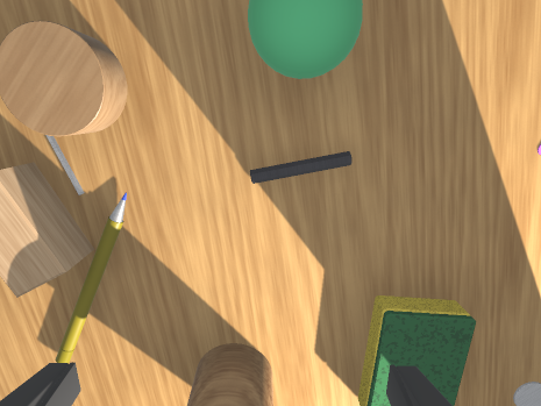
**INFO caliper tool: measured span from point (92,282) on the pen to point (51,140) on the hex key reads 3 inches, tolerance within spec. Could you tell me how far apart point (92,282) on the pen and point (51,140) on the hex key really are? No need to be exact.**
As the crow flies, point (92,282) on the pen to point (51,140) on the hex key is 3 inches.

